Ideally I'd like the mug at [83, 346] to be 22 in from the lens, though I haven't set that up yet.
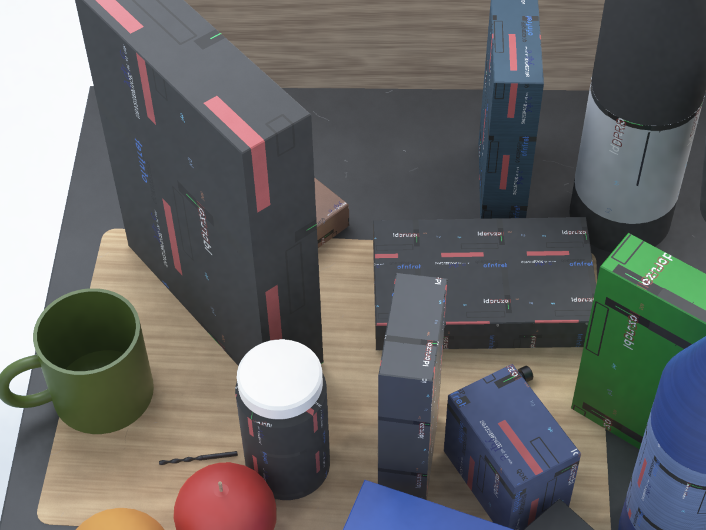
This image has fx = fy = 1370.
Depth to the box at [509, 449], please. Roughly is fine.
38 in
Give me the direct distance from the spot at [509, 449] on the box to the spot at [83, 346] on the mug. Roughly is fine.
14 in
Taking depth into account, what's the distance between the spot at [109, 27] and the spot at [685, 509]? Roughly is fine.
20 in
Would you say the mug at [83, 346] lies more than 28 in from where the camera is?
Yes
